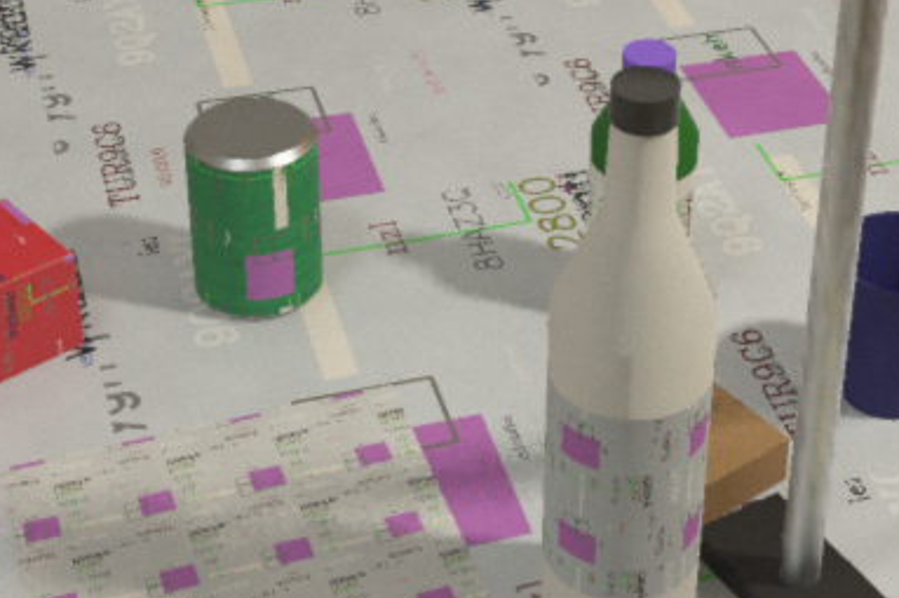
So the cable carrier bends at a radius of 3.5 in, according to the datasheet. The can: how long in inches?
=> 5
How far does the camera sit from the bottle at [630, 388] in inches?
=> 36.6
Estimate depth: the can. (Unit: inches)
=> 46.4
